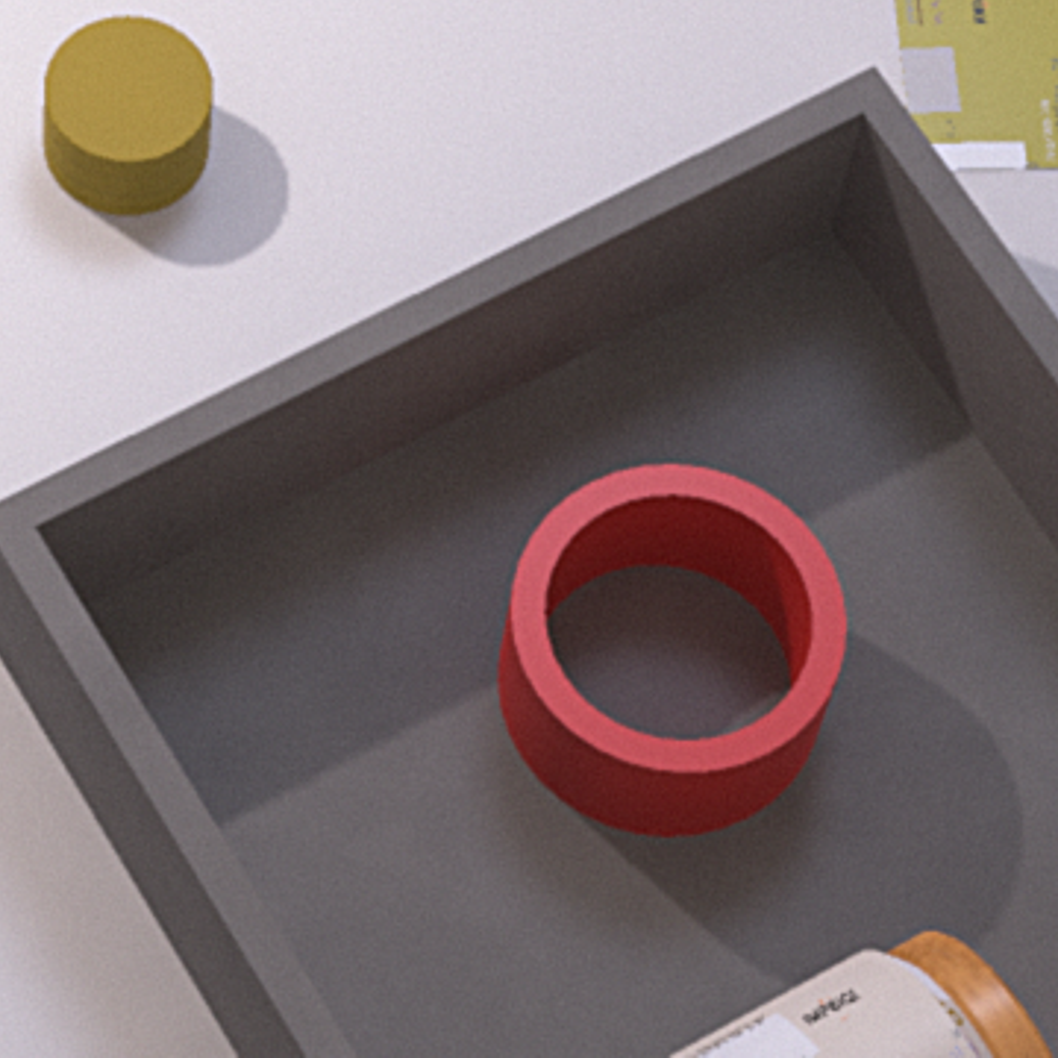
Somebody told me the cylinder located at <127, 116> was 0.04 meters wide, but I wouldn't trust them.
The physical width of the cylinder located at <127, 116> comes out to 0.05 meters.
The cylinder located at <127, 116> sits 1.6 meters from the camera.
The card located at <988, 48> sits 1.66 meters from the camera.
